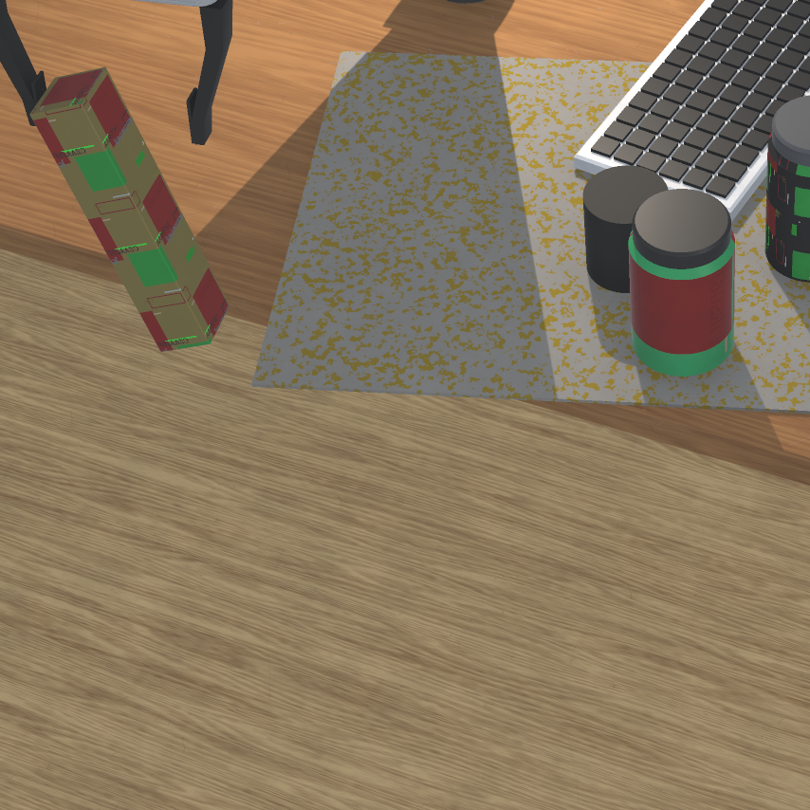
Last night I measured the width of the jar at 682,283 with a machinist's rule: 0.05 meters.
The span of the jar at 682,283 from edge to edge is 0.05 meters.
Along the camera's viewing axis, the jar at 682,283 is 1.1 meters out.
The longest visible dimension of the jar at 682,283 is 0.09 meters.
